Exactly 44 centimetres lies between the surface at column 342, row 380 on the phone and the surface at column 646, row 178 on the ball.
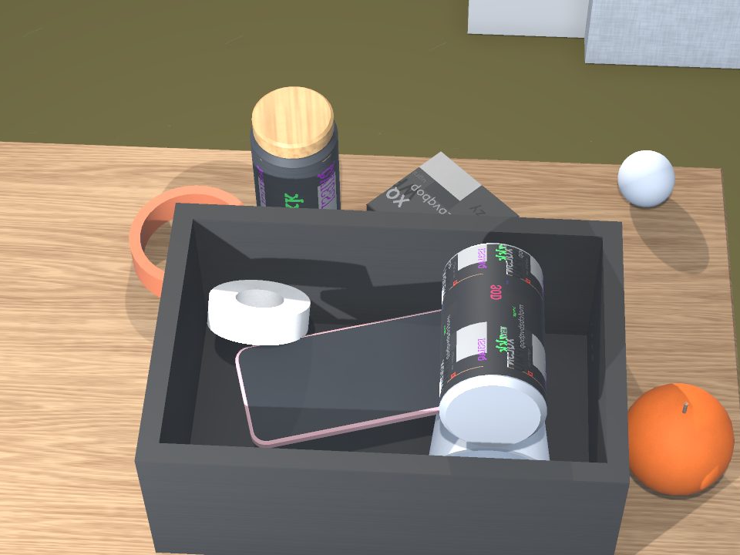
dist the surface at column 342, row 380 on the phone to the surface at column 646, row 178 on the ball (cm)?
44 centimetres
